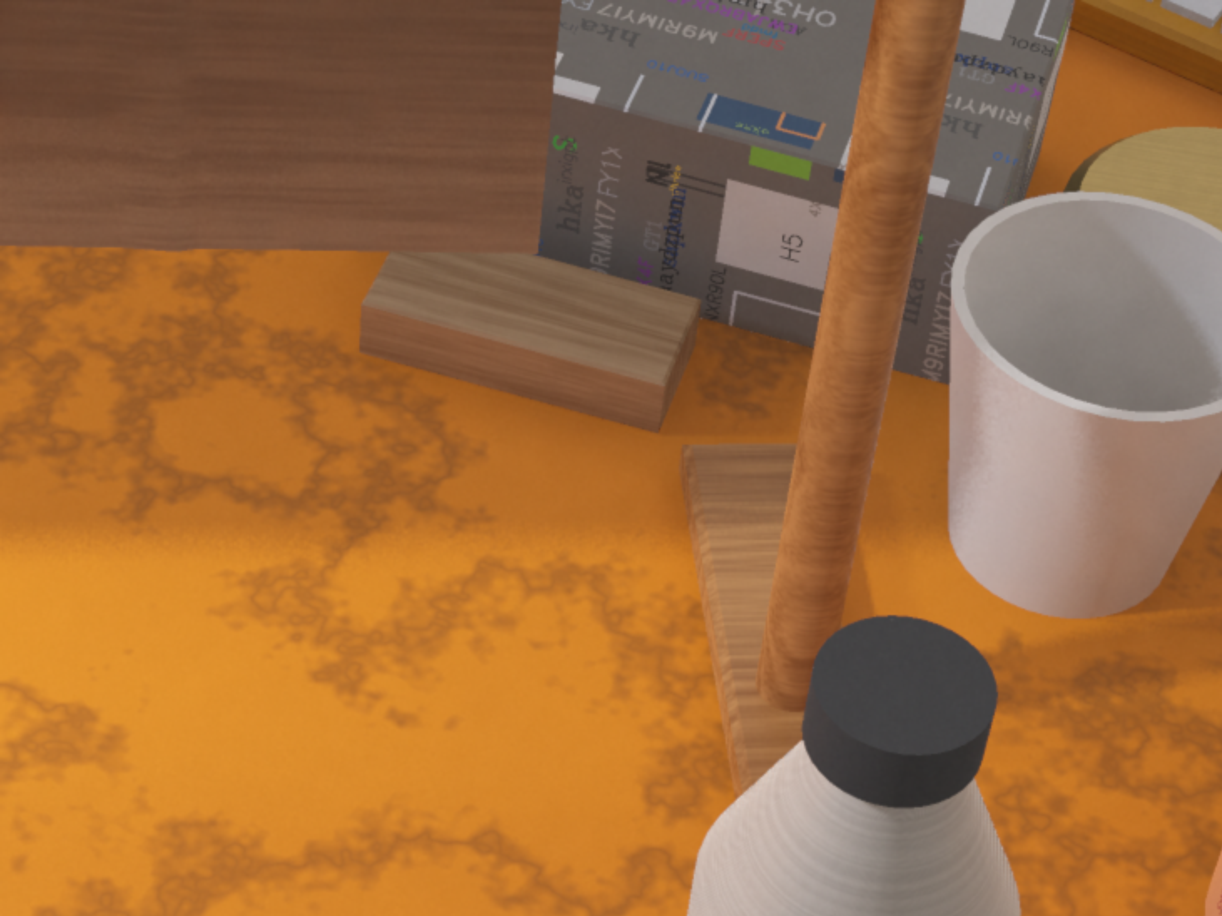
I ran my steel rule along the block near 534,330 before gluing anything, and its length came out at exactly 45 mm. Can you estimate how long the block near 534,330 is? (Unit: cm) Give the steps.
Actual size = 4.5 cm (your figure)
So the length is 4.5 cm.
